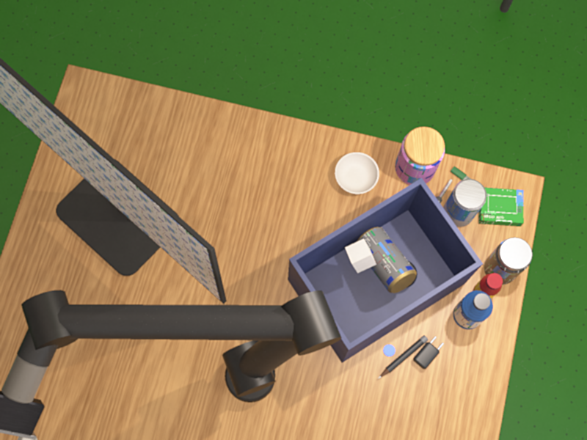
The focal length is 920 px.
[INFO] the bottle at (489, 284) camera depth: 1.76m
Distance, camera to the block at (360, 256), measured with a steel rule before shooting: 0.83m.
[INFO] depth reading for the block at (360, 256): 0.83m
